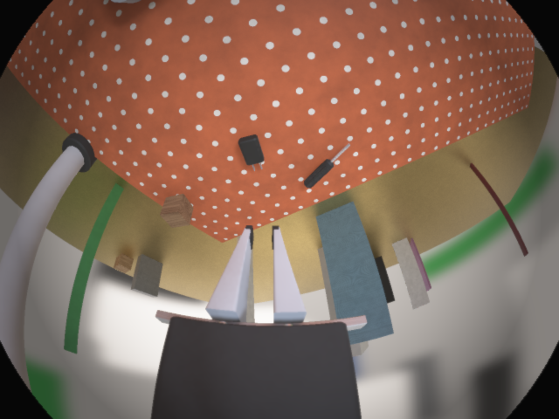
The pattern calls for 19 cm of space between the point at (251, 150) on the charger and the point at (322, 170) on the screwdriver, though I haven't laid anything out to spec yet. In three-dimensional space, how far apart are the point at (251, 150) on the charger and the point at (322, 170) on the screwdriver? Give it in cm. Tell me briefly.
13 cm

